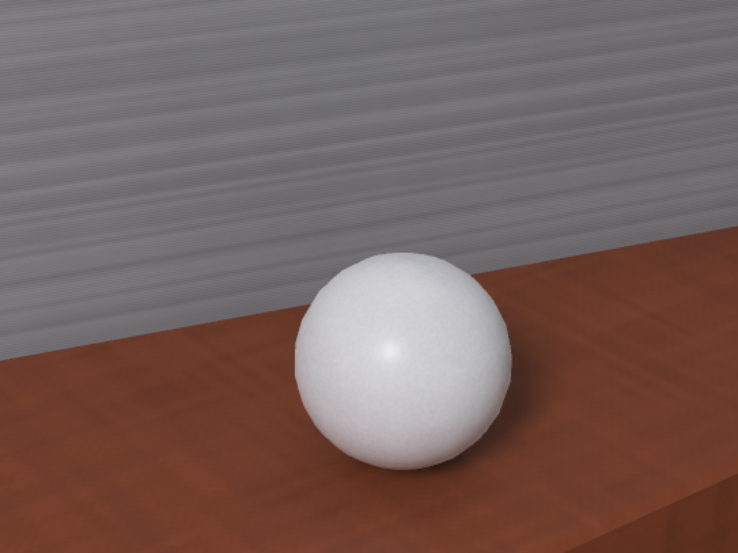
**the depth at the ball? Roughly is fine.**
33 cm

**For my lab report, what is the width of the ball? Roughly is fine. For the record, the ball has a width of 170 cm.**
I think there's been a mix-up: it looks like 4 cm, not 170 cm.

